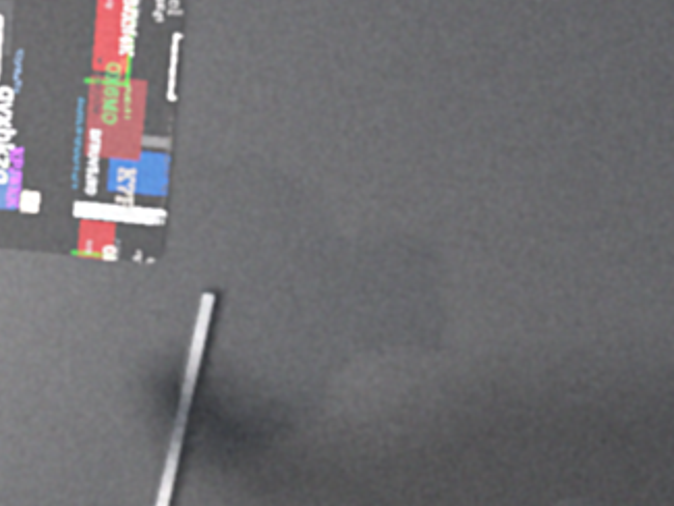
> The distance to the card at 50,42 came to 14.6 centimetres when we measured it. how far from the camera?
That's given as 14.6 centimetres.
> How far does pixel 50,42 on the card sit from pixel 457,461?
10 centimetres
